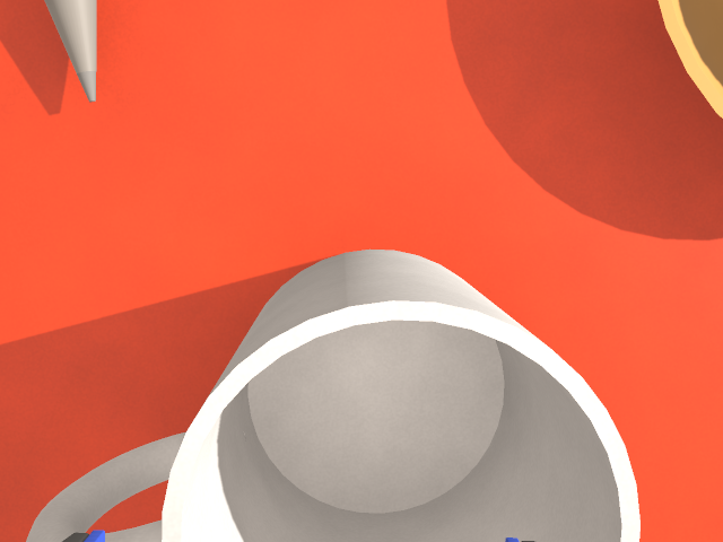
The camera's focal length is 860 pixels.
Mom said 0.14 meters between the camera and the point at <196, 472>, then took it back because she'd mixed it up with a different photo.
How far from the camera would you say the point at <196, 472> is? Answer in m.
0.143
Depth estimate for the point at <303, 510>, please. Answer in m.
0.222
